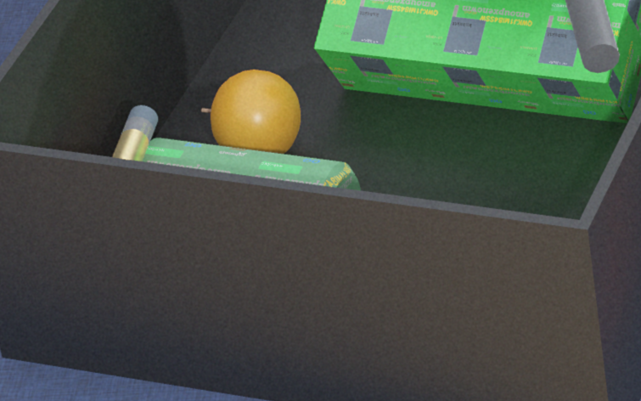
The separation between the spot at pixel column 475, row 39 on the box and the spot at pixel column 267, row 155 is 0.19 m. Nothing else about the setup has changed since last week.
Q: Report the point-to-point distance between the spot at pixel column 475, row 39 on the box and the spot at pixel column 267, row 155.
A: 0.19 m
